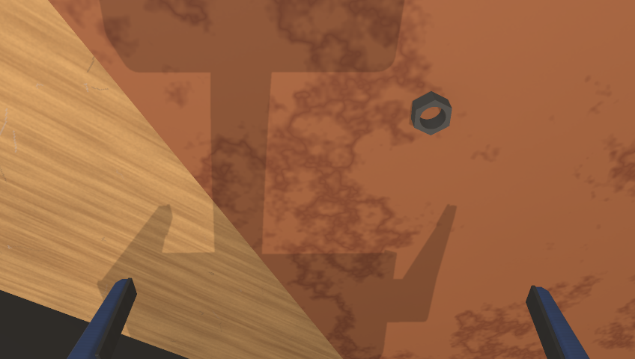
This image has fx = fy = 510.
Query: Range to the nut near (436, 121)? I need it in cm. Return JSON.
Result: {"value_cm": 13.9}
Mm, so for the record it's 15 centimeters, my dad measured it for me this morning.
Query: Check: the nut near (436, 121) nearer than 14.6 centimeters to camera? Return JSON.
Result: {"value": false}
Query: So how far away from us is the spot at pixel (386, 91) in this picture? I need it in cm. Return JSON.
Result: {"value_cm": 14.6}
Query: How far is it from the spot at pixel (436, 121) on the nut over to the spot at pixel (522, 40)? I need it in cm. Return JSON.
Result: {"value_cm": 3.2}
